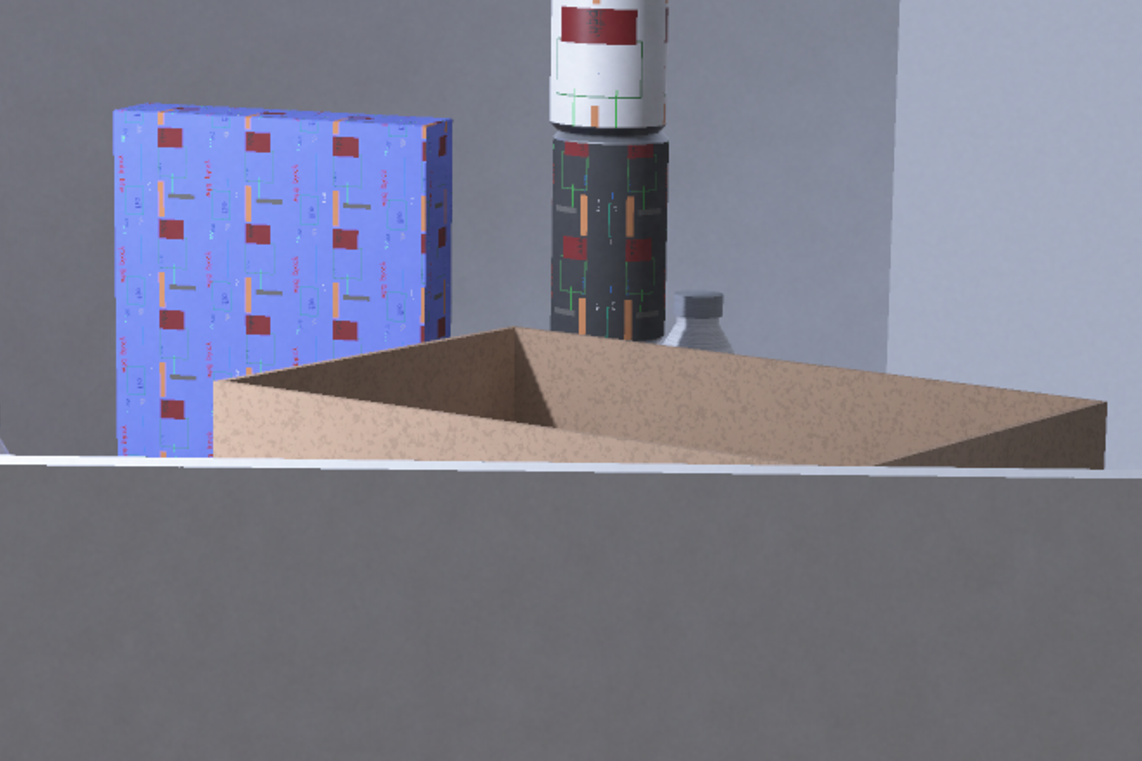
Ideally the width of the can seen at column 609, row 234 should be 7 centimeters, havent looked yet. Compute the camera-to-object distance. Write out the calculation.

Actual span ≈ 6.5 cm
Endpoints: (551, 234), (666, 236)
Span in pixels = √((666 − 551)² + (236 − 234)²) = 115 px
Focal length ≈ 3740 px
Distance = focal length × actual span / span in pixels = 3740 × 6.5 / 115 = 211.4 cm
